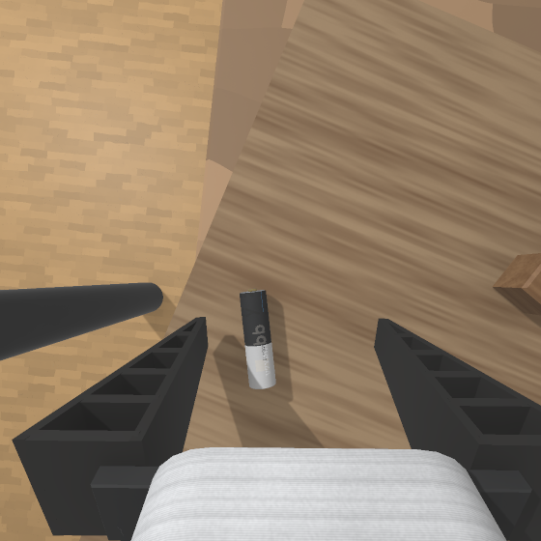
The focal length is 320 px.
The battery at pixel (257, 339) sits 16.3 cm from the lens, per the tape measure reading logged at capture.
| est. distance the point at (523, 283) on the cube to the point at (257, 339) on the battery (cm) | 13.5 |
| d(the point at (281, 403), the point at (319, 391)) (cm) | 2.2 |
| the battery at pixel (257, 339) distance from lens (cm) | 16.3 |
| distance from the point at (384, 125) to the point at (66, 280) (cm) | 101.8 |
